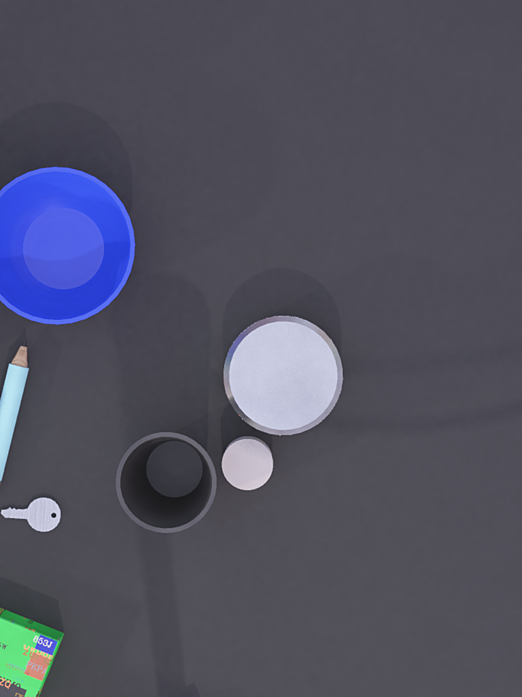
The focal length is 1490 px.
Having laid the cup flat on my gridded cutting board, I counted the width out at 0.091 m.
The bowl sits 1.469 m from the camera.
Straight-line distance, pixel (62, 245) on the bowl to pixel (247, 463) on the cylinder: 0.283 m.
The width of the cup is 0.091 m.
